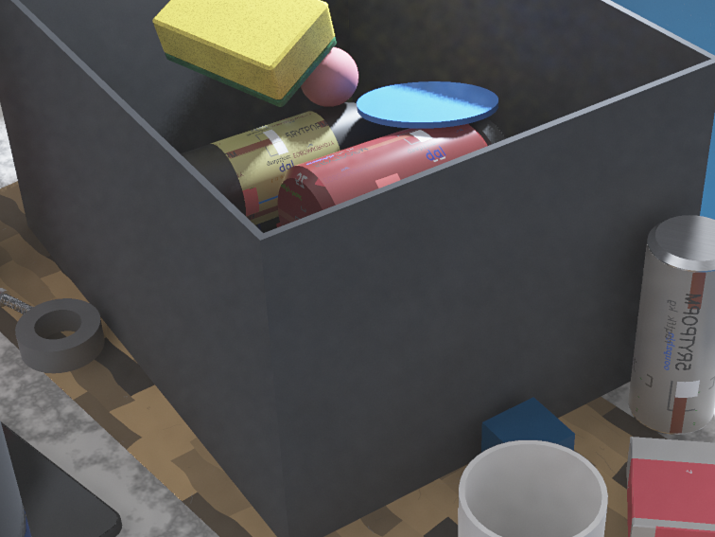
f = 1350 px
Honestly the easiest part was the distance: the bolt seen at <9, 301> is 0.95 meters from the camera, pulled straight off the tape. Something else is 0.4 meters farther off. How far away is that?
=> That would be 1.35 meters.
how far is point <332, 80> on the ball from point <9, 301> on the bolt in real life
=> 0.279 meters
